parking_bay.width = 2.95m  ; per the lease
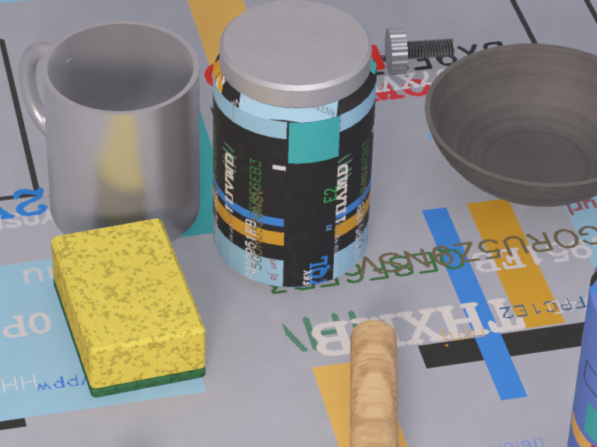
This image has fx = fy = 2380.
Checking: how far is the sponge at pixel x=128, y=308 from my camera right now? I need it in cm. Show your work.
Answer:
Physical span: about 6.9 cm
Edge pixels: (66, 319), (191, 294)
Span in pixels = sqrt((191 - 66)^2 + (319 - 294)^2) = 127 px
Distance = focal length * physical span / span in pixels = 2380 * 6.9 / 127 = 129.3 cm
